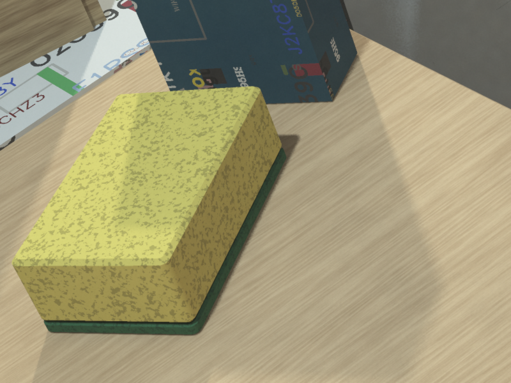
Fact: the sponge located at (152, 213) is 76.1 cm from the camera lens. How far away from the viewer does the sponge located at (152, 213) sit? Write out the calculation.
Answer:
Depth = 76.1 cm (given)
So the depth is 76.1 cm.
